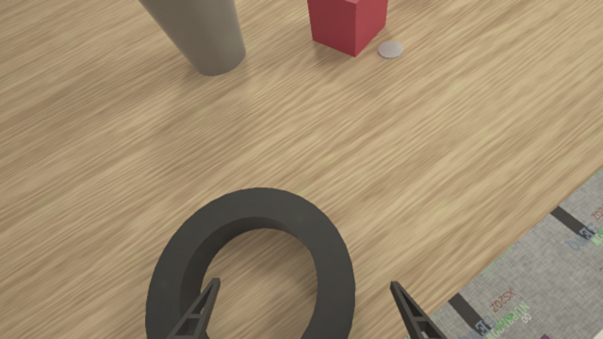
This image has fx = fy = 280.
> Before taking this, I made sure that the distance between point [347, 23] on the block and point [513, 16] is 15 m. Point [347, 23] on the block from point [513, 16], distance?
That 15 m doesn't fit this picture. I'd estimate 15 cm.
